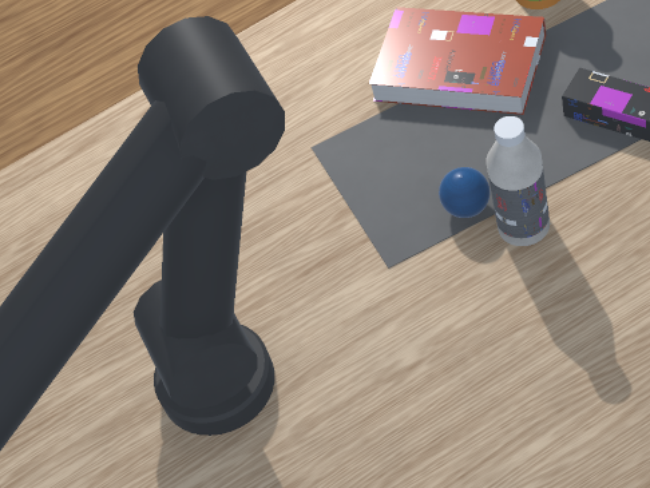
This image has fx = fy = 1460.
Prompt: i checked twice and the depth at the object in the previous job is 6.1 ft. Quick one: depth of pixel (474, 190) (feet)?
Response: 5.3

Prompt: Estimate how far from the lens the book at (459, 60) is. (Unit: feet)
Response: 5.7

